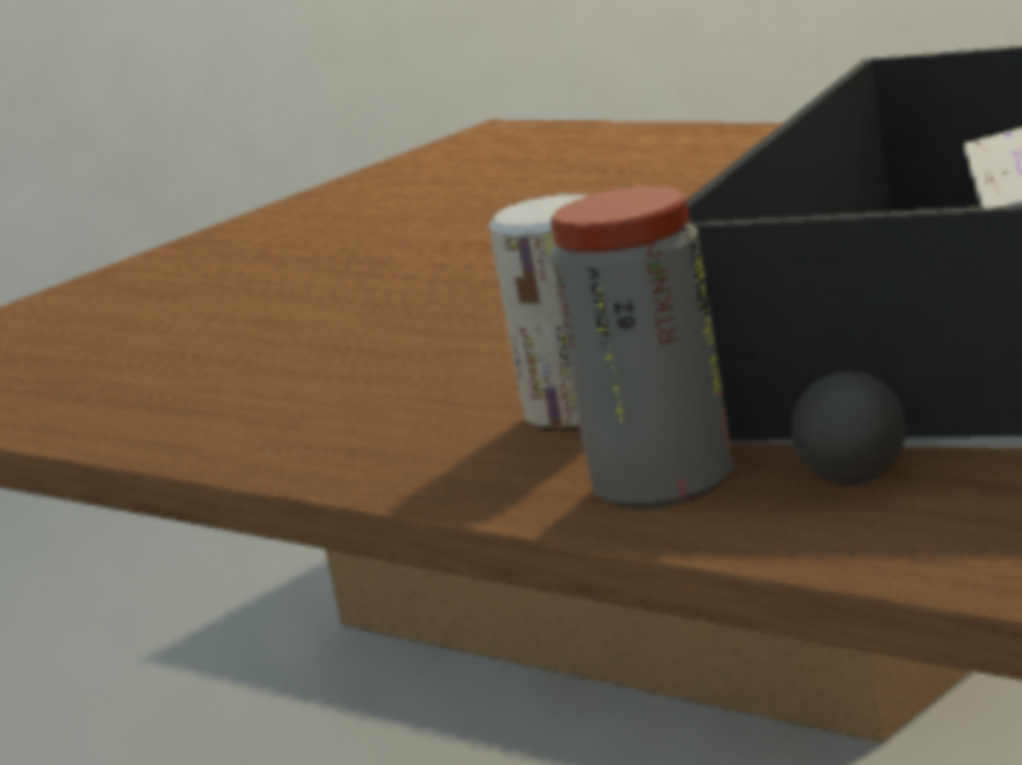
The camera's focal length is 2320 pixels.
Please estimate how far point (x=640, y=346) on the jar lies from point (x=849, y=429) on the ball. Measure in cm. 11 cm
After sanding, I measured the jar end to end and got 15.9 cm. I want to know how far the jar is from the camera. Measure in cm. 114.4 cm
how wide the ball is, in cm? 5.5 cm
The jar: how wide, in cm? 7.1 cm
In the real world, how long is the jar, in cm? 15.9 cm
